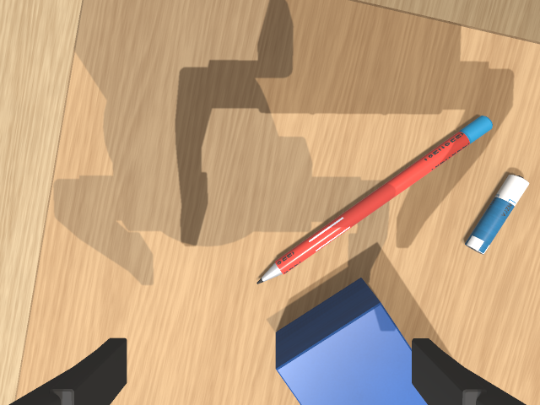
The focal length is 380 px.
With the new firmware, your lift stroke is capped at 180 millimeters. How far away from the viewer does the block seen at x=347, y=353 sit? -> 176 millimeters.
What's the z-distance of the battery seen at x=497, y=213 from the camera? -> 200 millimeters.
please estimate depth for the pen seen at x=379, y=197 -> 201 millimeters.
